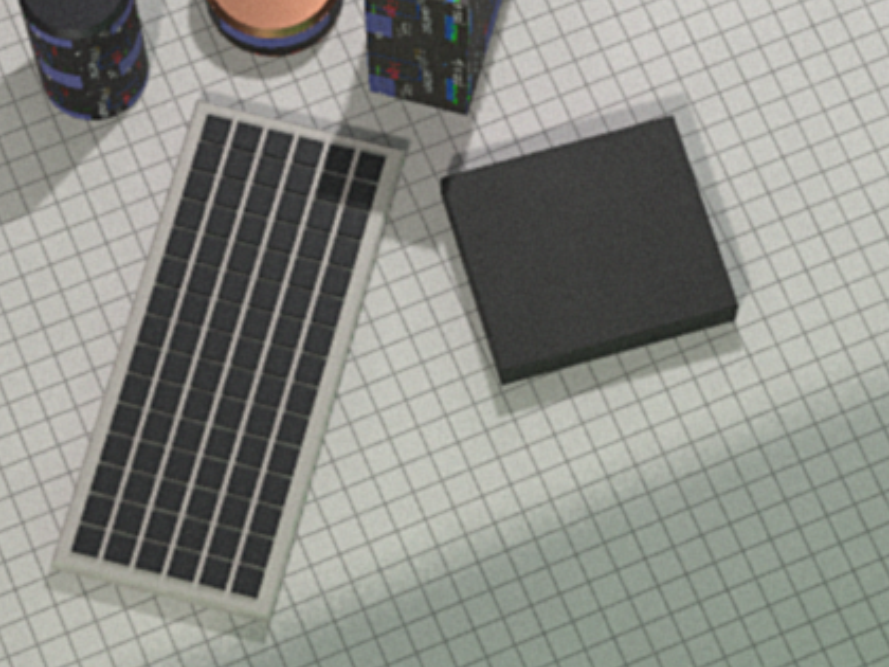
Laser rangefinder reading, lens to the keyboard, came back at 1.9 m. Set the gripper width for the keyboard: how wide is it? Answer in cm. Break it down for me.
Depth = 190.0 cm (as stated)
Edges: (125, 329), (337, 390)
Apparent span = √((337 − 125)² + (390 − 329)²) = 221 px
Focal length ≈ 3340 px
True span = depth × apparent span ÷ focal length = 190.0 × 221 ÷ 3340 = 12.6 cm
